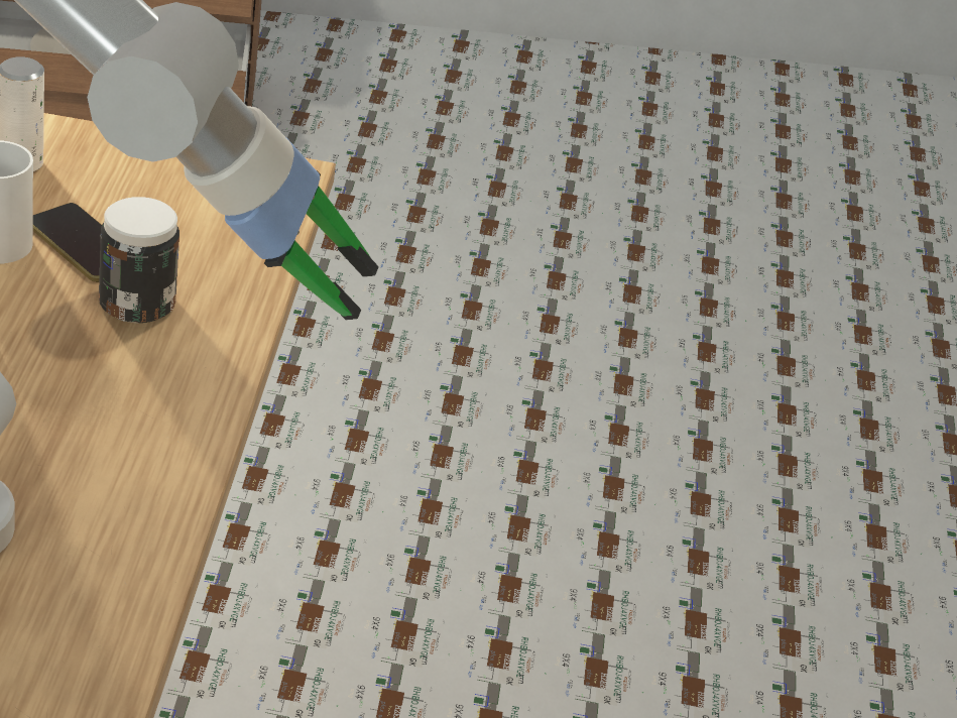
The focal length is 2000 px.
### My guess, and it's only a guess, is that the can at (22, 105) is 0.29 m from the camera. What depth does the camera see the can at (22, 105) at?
Depth: 2.32 m.

